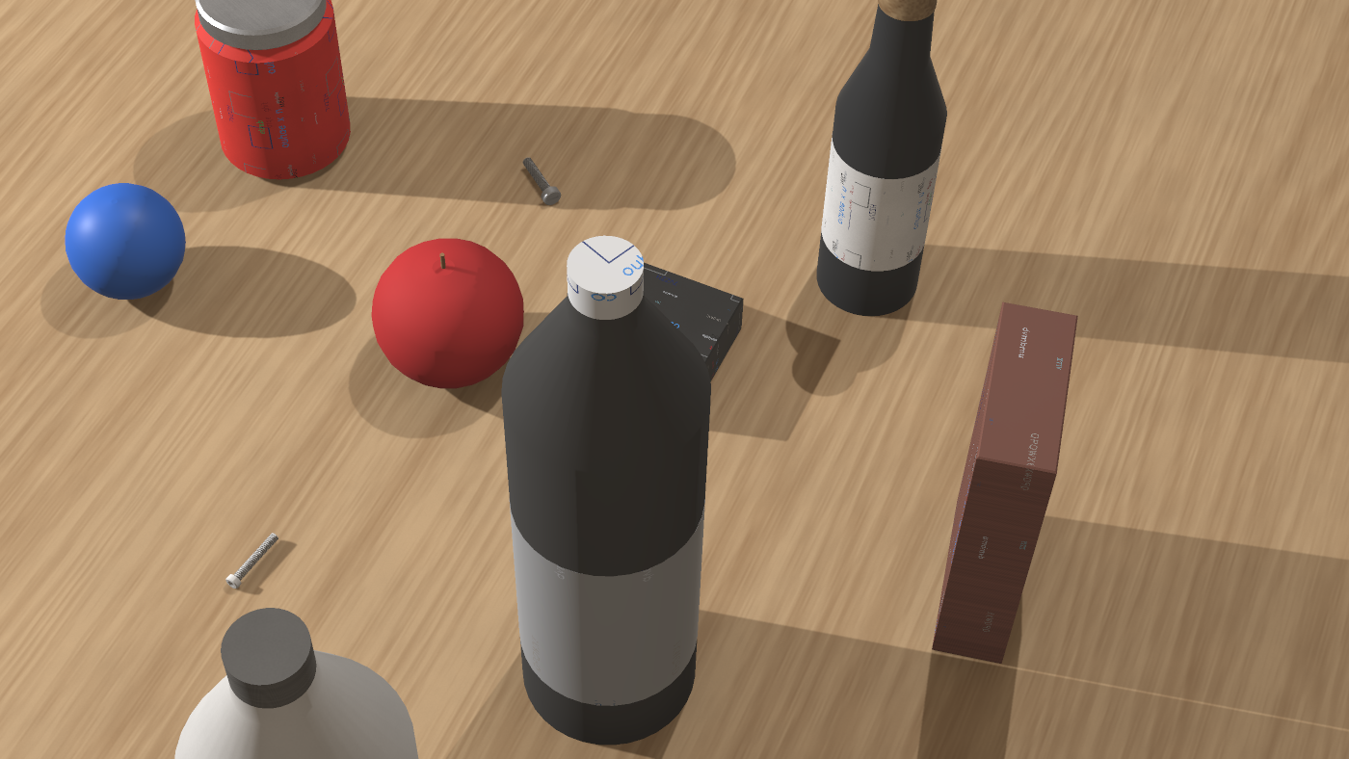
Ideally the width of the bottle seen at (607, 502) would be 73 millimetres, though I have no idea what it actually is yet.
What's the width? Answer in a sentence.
The true width of the bottle seen at (607, 502) is 84 millimetres.
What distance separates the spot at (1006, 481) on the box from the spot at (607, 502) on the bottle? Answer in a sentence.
The distance from the spot at (1006, 481) on the box to the spot at (607, 502) on the bottle is 195 millimetres.
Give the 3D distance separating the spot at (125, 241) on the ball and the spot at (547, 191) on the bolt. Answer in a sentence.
The direct distance between the spot at (125, 241) on the ball and the spot at (547, 191) on the bolt works out to 250 millimetres.
